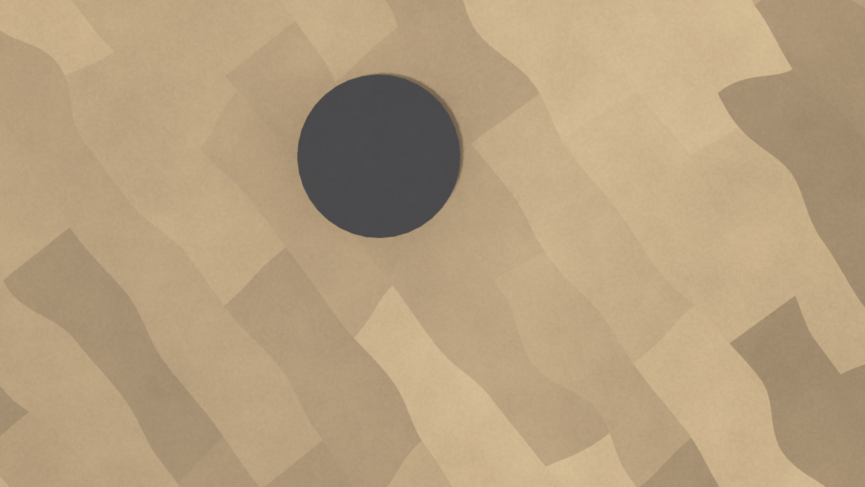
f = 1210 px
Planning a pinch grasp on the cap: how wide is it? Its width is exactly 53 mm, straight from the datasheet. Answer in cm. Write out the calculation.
Real size ≈ 5.3 cm (given)
So the width is 5.3 cm.
